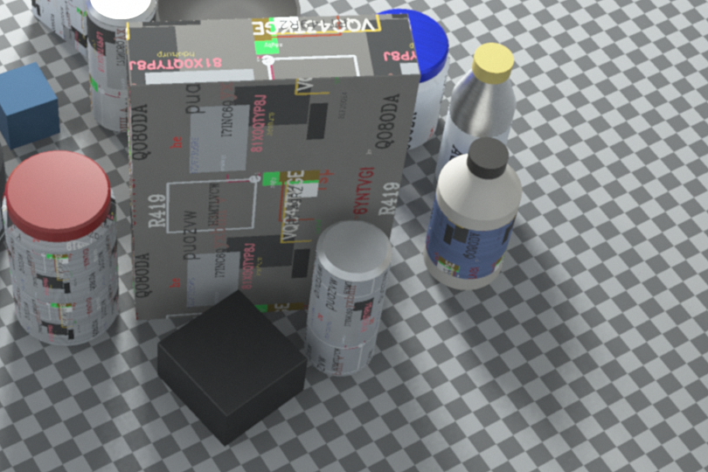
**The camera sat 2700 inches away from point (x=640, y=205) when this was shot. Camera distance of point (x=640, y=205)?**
I think there's been a mix-up: it looks like 54.2 inches, not 2700 inches.

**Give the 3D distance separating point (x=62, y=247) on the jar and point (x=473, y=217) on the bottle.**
11.9 inches

